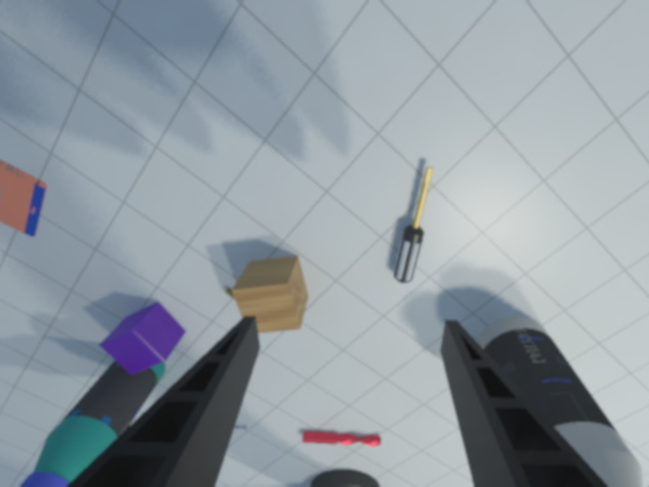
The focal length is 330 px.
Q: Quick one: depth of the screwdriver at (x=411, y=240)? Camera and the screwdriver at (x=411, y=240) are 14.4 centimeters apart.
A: 14.4 centimeters.
